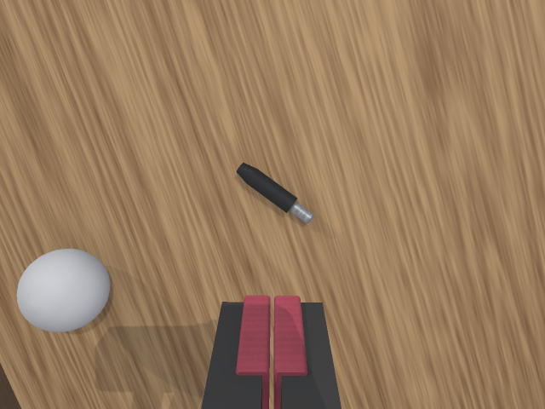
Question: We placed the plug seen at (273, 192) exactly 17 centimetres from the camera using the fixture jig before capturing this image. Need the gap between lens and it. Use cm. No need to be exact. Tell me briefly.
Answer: From what you told me, 17 centimetres.

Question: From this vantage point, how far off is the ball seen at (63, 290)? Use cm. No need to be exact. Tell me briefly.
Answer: Depth: 17 centimetres.

